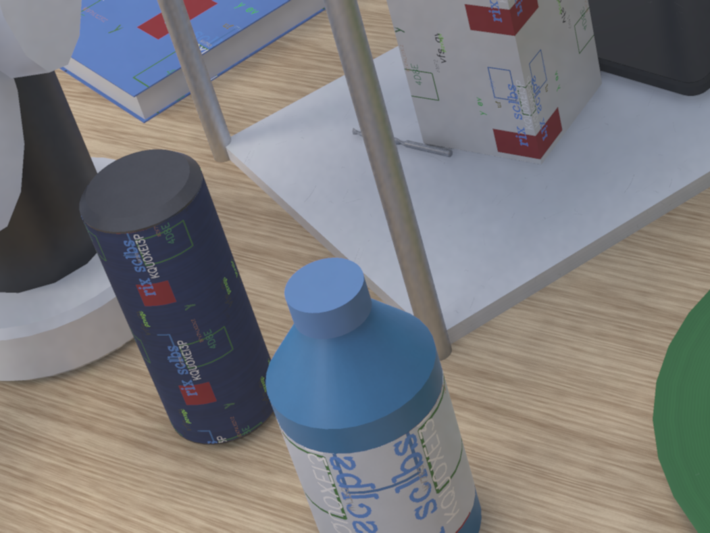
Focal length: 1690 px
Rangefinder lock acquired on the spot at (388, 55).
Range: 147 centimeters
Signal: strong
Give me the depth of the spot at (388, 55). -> 147 centimeters
